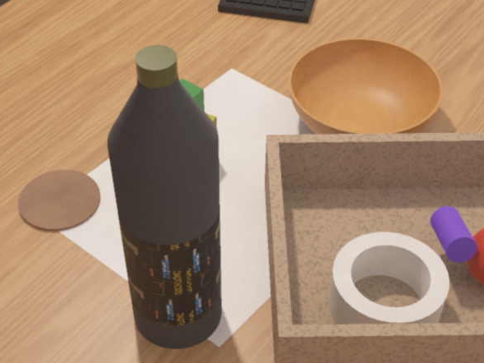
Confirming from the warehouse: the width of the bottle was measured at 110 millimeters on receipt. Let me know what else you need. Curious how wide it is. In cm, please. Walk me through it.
Physical span ≈ 11.0 cm (your figure)
There's nothing to calculate: the width is 11.0 cm.
